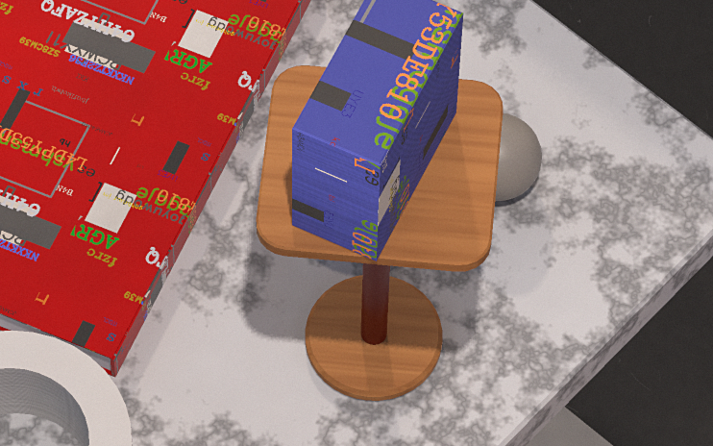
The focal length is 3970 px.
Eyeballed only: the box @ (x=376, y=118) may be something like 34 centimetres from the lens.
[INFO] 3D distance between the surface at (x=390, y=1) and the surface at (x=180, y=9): 30 centimetres
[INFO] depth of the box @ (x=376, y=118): 166 centimetres
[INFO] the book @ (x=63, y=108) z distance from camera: 194 centimetres
